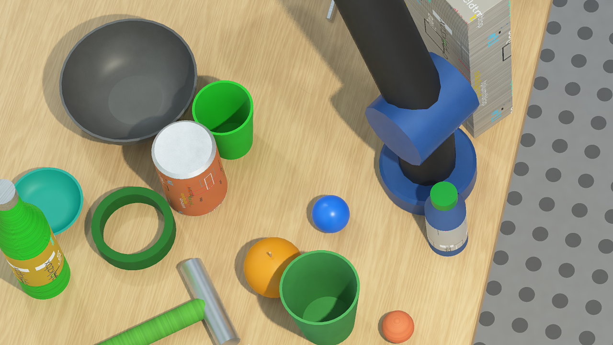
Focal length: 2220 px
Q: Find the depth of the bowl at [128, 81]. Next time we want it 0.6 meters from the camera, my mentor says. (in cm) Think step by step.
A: Actual span ≈ 16.3 cm
Endpoints: (73, 121), (184, 40)
Apparent span = √((184 - 73)² + (121 - 40)²) = 137 px
Depth = focal length × actual span / apparent span = 2220 × 16.3 / 137 = 264.1 cm
